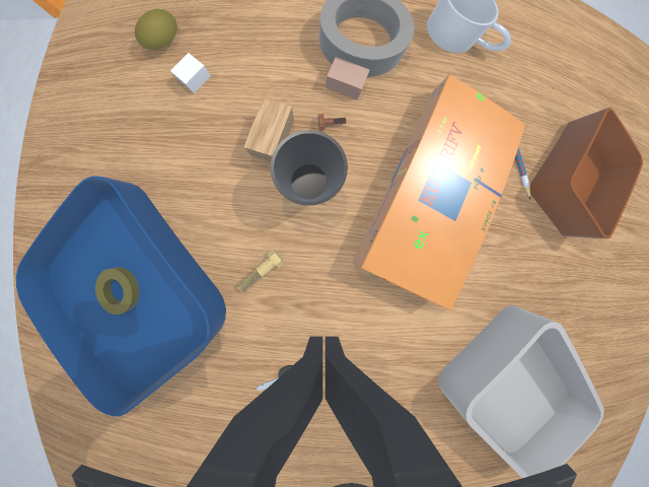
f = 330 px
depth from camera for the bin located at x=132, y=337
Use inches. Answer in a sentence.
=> Measured from the camera, the bin located at x=132, y=337 is 14.7 inches away.
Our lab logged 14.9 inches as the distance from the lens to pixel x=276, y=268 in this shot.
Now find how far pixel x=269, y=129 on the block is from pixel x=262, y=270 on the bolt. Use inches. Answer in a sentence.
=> In the real scene, pixel x=262, y=270 on the bolt and pixel x=269, y=129 on the block are separated by 6 inches, point to point.
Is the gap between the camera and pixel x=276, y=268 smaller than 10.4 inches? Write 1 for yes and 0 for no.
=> 0
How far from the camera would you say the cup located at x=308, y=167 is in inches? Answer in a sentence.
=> Along the camera's viewing axis, the cup located at x=308, y=167 is 14.6 inches out.
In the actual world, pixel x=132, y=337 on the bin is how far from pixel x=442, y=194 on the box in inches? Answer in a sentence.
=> A straight line from pixel x=132, y=337 on the bin to pixel x=442, y=194 on the box would be 16.1 inches long.
